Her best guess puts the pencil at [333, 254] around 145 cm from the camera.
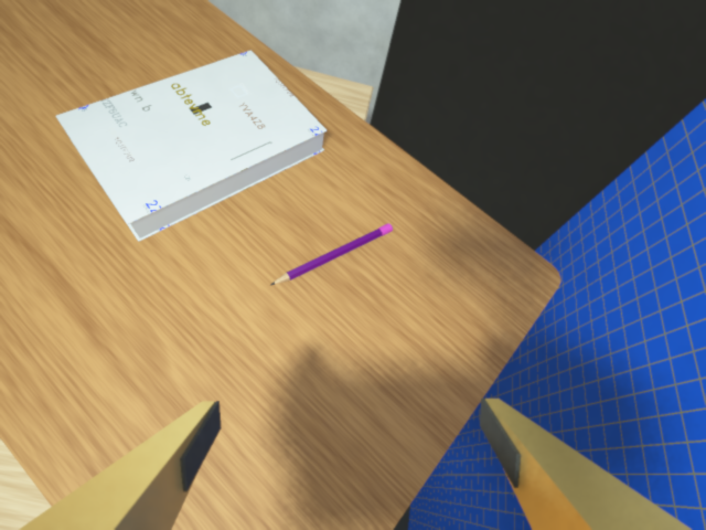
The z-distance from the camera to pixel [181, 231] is 36 cm.
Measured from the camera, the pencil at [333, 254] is 36 cm away.
